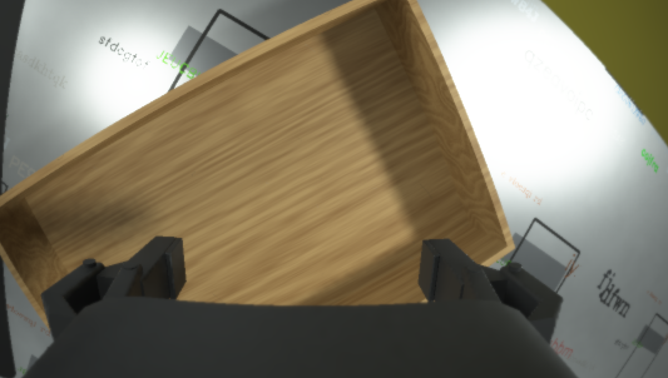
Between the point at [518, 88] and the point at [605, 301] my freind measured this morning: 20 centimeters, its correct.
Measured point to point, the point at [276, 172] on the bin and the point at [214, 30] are 7.7 centimeters apart.
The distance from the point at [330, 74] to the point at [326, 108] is 1.7 centimeters.
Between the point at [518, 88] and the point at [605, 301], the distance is 20 centimeters.
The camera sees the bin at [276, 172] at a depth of 20.5 centimeters.
